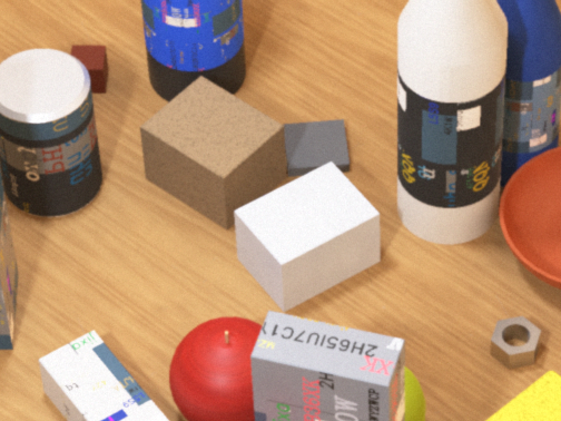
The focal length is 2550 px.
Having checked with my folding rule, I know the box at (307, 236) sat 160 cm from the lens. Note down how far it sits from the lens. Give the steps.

Depth = 160.0 cm (your figure)
No estimate is needed, so the answer is 160.0 cm.
